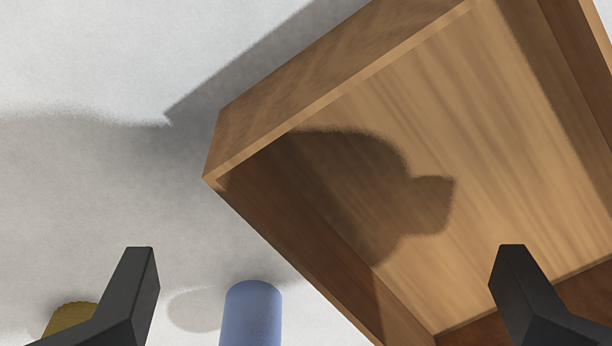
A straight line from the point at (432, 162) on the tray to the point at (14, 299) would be 15.9 centimeters long.
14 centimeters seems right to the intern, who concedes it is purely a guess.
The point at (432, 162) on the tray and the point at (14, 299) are 15.9 centimeters apart.
